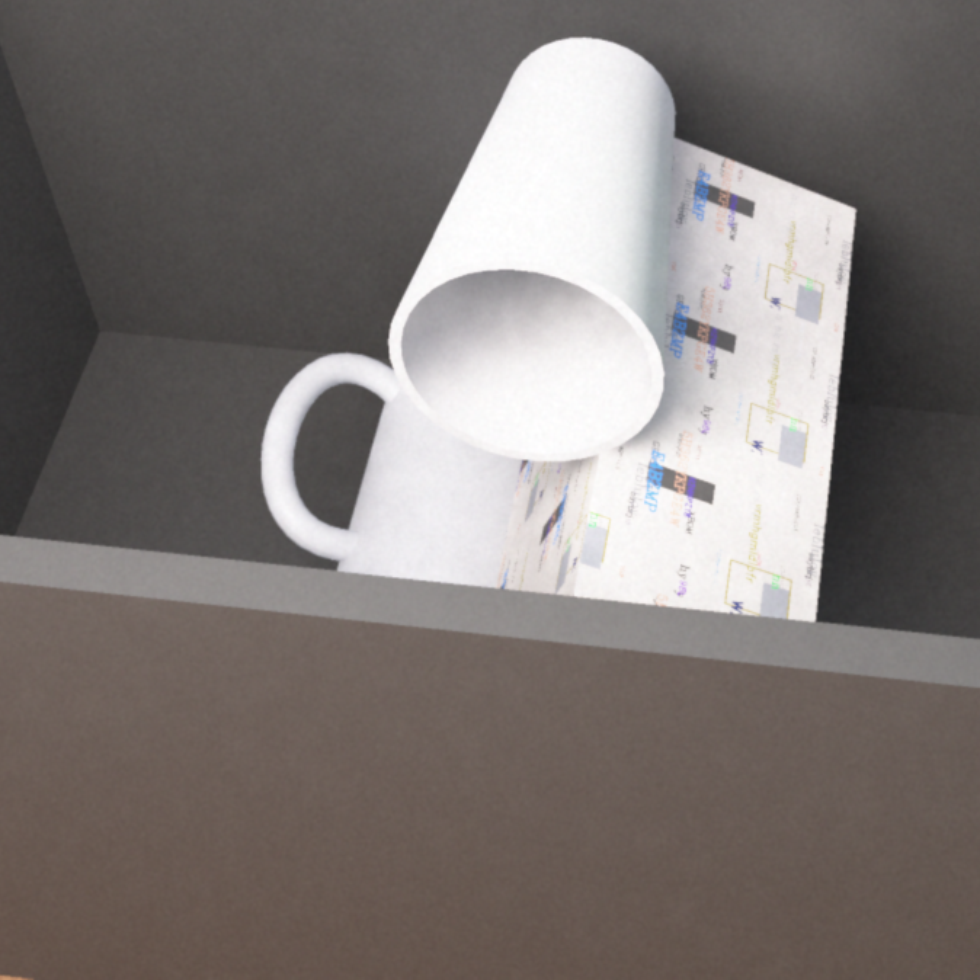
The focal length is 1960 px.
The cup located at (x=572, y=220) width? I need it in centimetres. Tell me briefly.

That'd be about 6.2 centimeters.

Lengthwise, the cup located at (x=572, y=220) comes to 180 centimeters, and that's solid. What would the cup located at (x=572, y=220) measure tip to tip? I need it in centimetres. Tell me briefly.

About 11.9 centimeters, going by the photo. Is 180 centimeters a typo?

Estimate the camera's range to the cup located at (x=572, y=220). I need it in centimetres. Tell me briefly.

Estimated at 49.1 centimeters.

